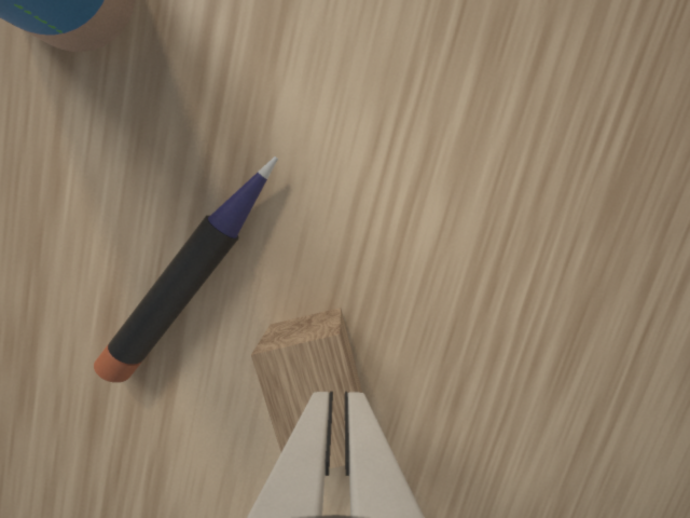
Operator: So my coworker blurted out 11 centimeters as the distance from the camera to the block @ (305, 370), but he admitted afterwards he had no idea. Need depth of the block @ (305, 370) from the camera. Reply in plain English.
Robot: About 13 centimeters.
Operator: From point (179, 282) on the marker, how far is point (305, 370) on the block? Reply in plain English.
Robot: About 7 centimeters.
